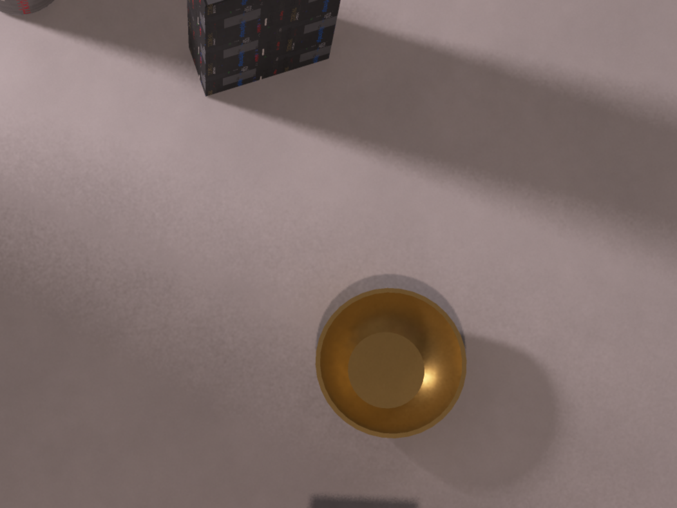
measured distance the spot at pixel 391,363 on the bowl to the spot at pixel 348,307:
5.3 centimeters.
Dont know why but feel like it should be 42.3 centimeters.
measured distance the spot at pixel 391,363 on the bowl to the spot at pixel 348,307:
5.3 centimeters.
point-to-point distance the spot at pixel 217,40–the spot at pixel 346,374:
23.8 centimeters.
